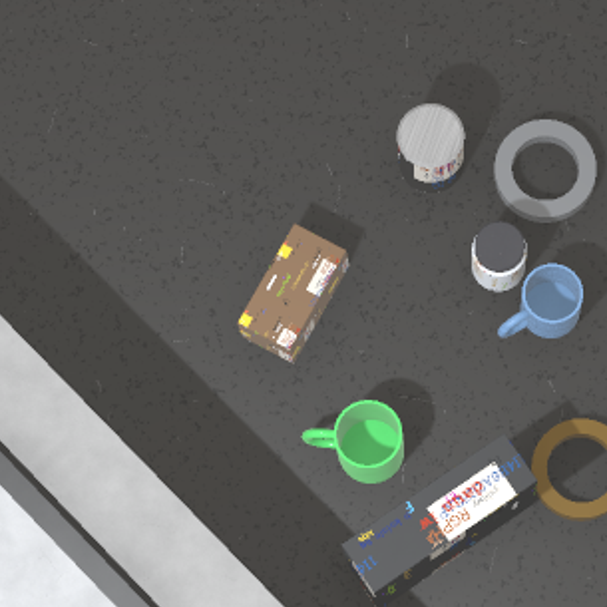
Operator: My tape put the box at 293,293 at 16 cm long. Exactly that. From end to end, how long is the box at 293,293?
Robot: 16 cm
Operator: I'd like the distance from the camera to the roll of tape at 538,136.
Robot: about 334 cm
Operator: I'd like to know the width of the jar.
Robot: about 7 cm
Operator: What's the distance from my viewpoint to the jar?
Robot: about 320 cm
